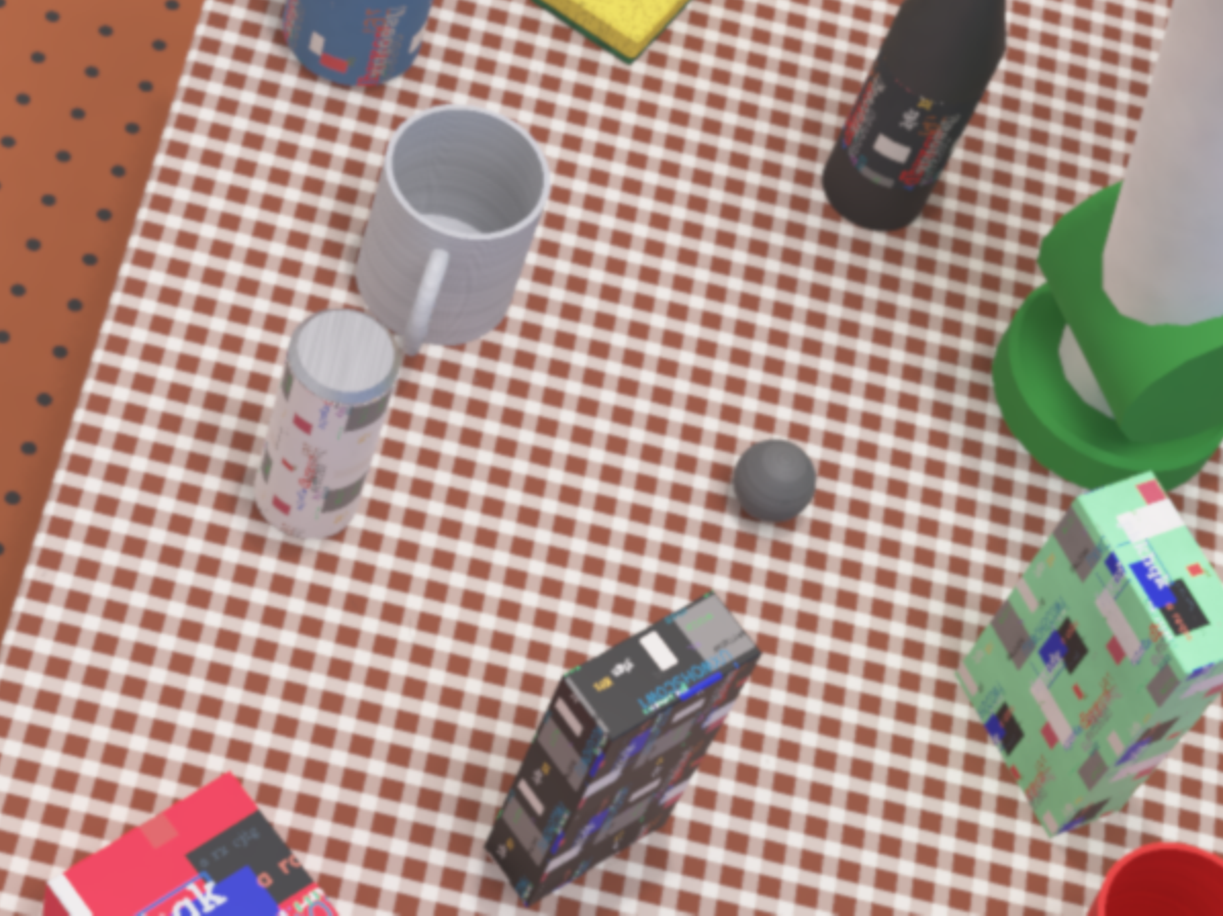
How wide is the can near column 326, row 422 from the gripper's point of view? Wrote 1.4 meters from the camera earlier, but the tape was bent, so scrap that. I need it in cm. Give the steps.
Distance from the camera ≈ 142.1 cm
Edges: (273, 408), (377, 439)
Span in the image = sqrt((377 - 273)^2 + (439 - 408)^2) = 109 px
Focal length ≈ 3020 px
True span = distance from the camera * span in the image / focal length = 142.1 * 109 / 3020 = 5.1 cm
